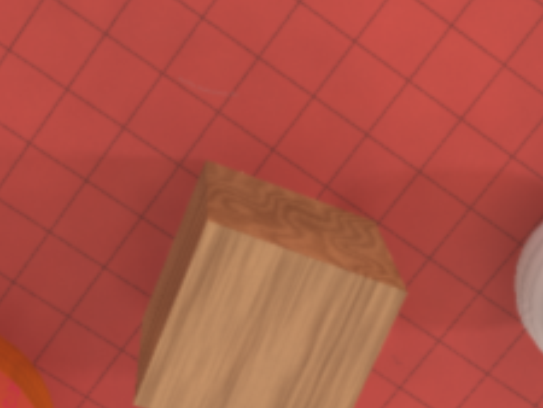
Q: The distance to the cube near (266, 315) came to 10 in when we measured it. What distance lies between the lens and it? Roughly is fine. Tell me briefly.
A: 10 in, going by the figure you gave.
